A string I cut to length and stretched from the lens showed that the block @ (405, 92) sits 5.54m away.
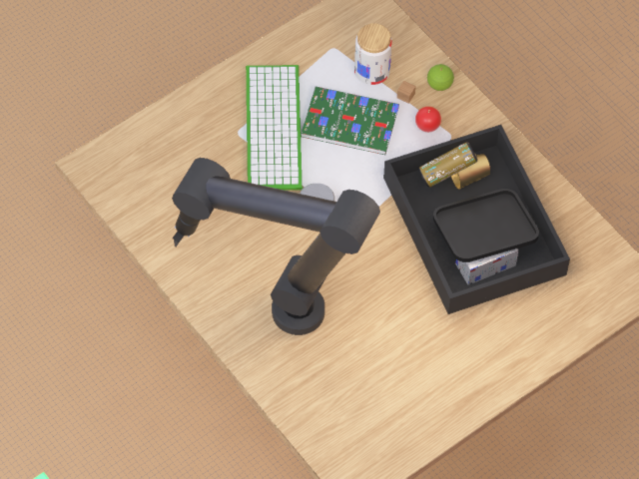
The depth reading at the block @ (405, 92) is 5.54m.
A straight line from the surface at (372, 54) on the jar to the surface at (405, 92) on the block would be 0.13m long.
